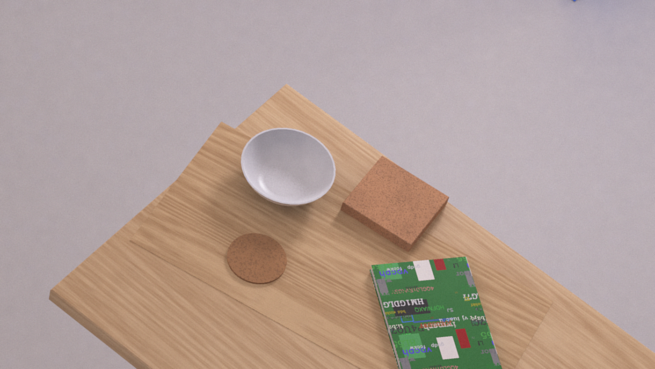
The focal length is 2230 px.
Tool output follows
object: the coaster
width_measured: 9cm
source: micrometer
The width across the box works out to 13cm.
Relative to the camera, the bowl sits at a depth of 344cm.
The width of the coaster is 9cm.
